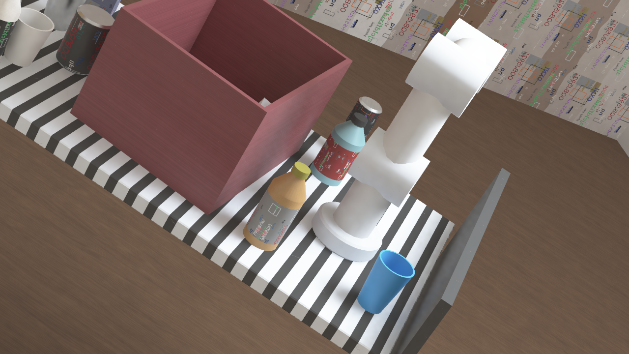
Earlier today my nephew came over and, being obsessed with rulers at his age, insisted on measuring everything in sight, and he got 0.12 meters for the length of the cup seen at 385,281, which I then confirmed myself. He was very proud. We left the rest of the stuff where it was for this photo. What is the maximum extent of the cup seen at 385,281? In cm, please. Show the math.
Real span = 12.0 cm, as given
There's nothing to calculate: the length is 12.0 cm.
